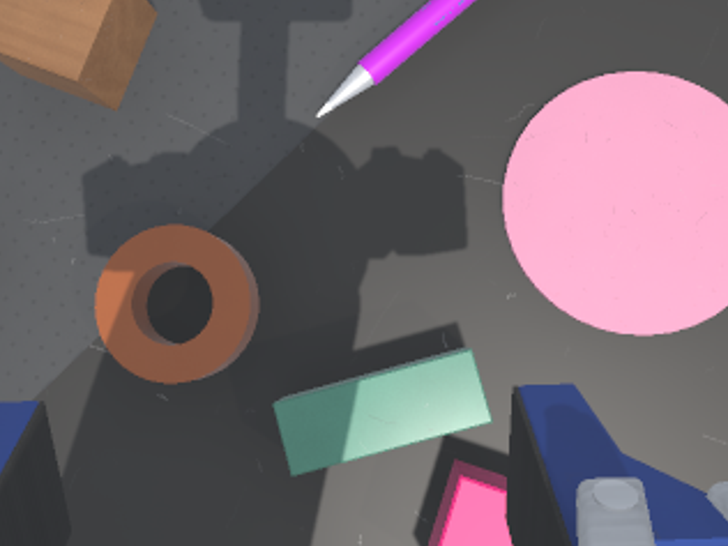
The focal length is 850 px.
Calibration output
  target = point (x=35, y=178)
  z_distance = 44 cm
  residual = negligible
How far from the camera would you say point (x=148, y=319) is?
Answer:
~43 cm
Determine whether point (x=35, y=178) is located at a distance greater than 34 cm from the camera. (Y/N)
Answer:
Y
